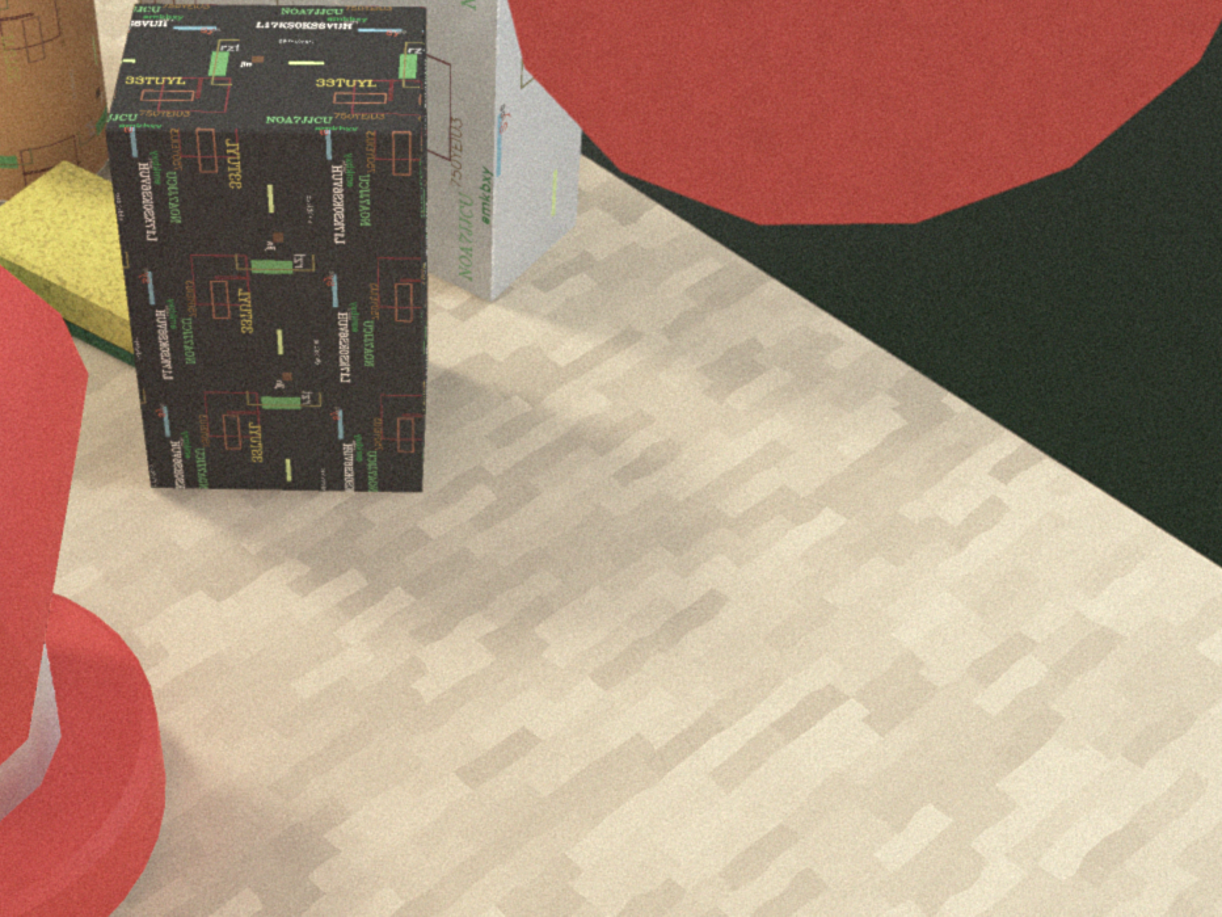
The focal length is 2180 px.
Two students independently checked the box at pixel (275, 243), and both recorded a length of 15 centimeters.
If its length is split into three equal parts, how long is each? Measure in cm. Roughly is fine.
5 centimeters
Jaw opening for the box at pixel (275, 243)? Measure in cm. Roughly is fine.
9 centimeters
